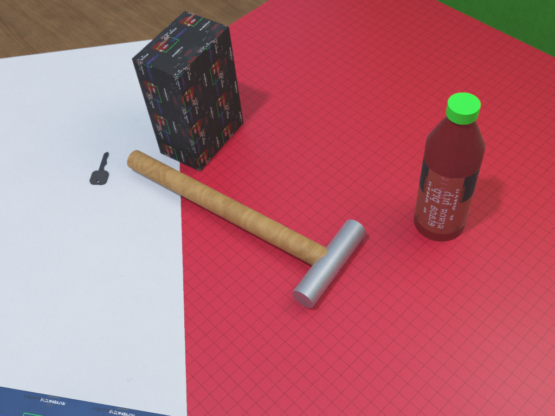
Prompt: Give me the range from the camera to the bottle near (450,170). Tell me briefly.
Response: Roughly 65.4 cm from the viewpoint.

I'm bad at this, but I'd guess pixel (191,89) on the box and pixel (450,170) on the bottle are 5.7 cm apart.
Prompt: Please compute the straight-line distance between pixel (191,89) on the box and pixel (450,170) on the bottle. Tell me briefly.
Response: Around 29.9 cm, point to point.

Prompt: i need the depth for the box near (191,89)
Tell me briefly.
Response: It's about 74.4 cm away.

